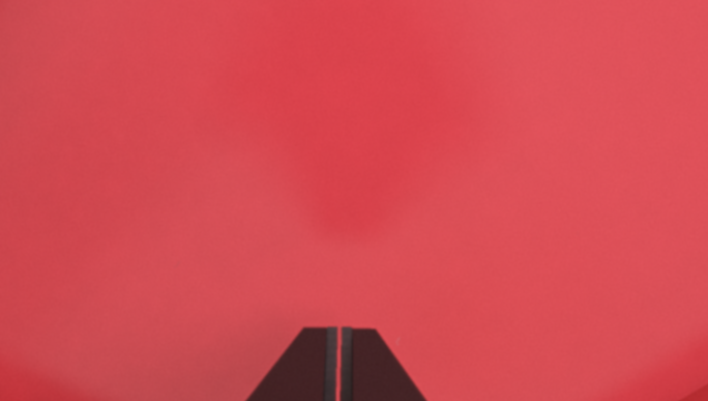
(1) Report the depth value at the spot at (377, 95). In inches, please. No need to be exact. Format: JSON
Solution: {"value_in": 5}
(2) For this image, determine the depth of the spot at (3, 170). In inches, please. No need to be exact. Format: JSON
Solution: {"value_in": 6}
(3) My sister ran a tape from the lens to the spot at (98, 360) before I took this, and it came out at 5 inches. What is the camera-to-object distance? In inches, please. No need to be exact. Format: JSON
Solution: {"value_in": 5}
